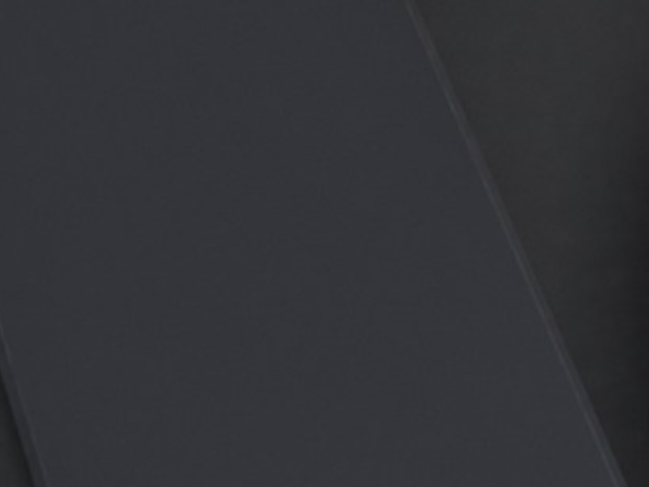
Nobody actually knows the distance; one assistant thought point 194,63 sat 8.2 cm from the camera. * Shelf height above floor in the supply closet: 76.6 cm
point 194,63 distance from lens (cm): 32.5
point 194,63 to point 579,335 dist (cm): 7
